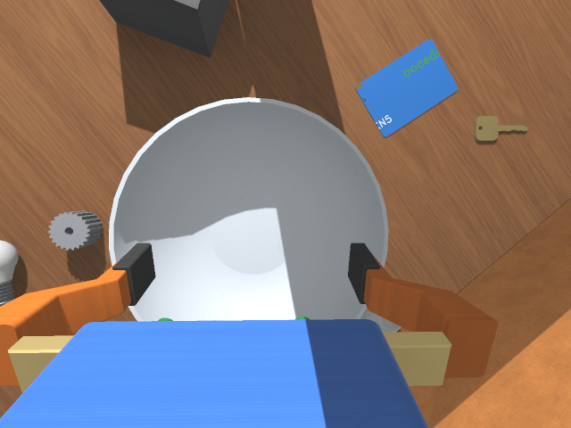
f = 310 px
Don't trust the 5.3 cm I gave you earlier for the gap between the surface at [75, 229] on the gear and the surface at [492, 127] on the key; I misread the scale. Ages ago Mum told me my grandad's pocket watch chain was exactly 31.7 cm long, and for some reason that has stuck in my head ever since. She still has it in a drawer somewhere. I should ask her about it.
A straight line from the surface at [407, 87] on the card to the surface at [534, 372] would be 56 cm long.
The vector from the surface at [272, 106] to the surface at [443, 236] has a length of 20.4 cm.
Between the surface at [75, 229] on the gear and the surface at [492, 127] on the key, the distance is 37.2 cm.
